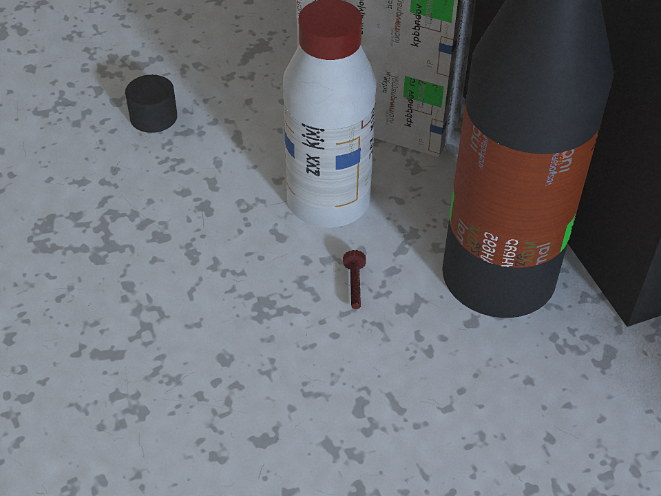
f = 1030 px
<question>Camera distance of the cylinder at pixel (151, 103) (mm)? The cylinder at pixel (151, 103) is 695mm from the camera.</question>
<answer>695</answer>
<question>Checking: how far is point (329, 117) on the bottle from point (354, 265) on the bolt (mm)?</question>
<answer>94</answer>
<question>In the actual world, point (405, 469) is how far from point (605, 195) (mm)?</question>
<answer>193</answer>
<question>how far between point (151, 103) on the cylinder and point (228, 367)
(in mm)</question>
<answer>207</answer>
